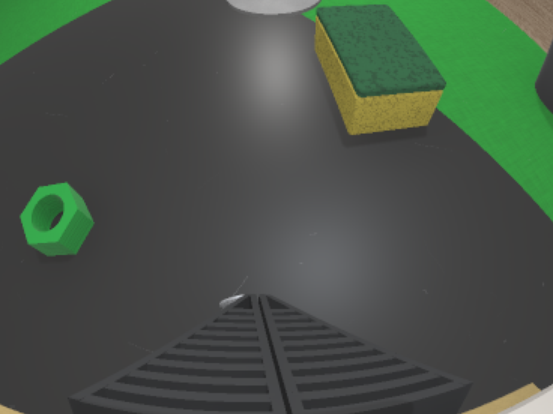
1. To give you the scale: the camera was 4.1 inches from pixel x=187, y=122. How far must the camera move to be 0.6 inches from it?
3.5 inches
